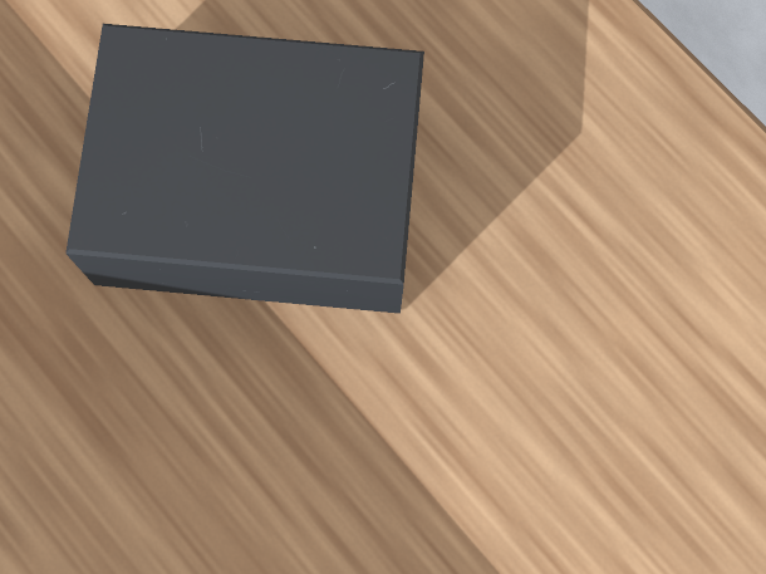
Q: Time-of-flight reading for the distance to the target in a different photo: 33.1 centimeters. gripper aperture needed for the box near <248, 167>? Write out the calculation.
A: Distance ≈ 25.6 cm
Endpoints: (82, 152), (412, 182)
Span in the image = sqrt((412 - 82)^2 + (182 - 152)^2) = 331 px
Focal length ≈ 1340 px
Actual span = distance * span in the image / focal length = 25.6 * 331 / 1340 = 6.3 cm
